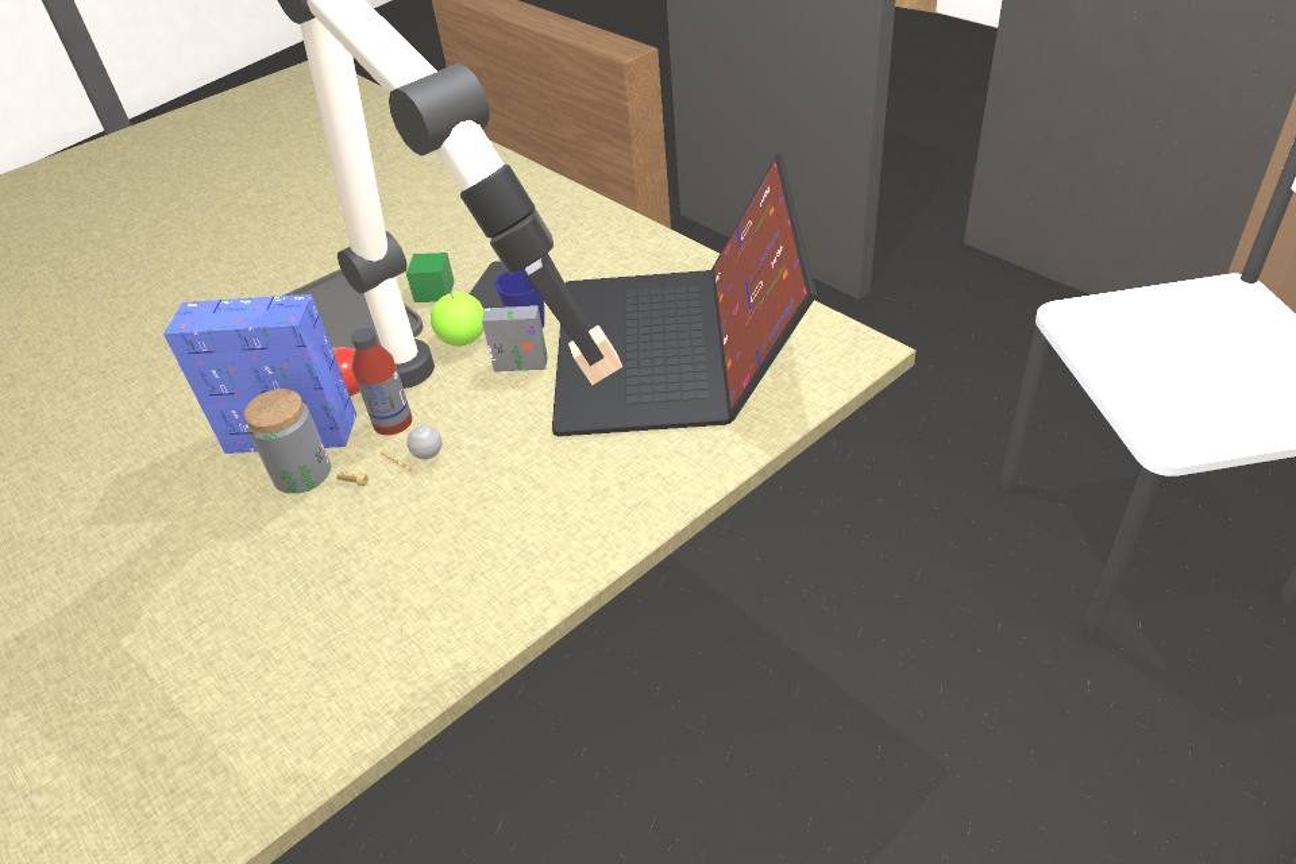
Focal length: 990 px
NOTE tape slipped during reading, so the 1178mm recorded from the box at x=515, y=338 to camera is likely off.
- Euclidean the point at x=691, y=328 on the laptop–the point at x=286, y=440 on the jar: 576mm
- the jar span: 133mm
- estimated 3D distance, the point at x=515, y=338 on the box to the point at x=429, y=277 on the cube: 243mm
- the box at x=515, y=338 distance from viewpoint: 1368mm
